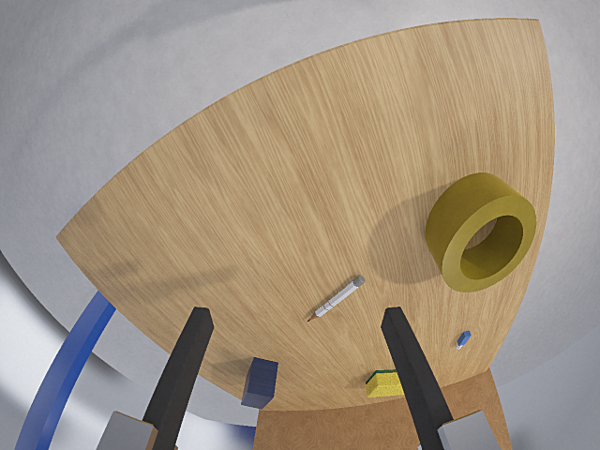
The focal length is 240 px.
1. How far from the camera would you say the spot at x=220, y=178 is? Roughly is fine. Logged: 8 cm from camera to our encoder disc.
21 cm.
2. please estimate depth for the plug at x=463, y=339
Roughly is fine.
33 cm.
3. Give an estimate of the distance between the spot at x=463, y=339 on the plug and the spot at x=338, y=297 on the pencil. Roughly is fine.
27 cm.
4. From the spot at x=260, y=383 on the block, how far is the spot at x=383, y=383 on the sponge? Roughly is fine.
24 cm.
